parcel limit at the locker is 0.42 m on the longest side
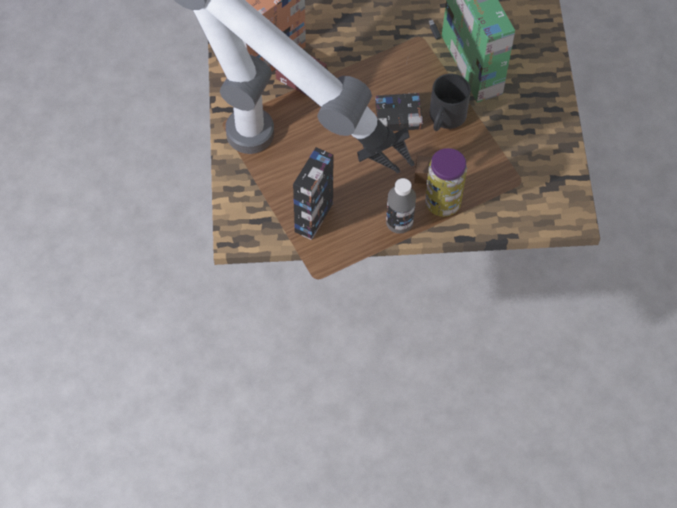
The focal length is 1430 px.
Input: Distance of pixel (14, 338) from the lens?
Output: 3.62 m
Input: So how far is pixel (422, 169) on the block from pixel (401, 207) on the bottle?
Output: 0.14 m
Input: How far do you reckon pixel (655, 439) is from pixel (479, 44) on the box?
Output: 1.21 m
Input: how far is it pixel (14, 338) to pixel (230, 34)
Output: 1.32 m
